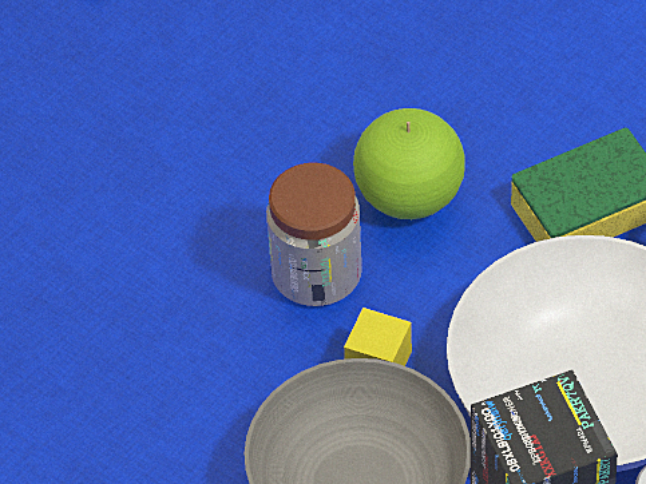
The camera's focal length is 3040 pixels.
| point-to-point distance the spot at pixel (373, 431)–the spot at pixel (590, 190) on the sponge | 0.25 metres. |
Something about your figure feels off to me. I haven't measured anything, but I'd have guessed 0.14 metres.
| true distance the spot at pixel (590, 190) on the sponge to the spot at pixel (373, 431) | 0.25 metres. |
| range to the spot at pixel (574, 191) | 2.24 metres. |
